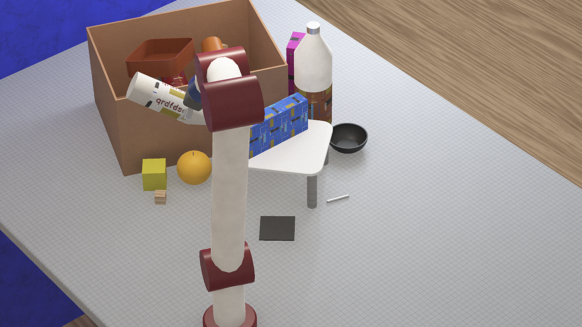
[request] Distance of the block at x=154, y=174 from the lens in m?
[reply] 3.28
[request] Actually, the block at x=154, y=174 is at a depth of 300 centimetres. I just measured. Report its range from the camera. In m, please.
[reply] 3
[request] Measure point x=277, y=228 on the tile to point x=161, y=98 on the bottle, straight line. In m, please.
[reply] 0.39
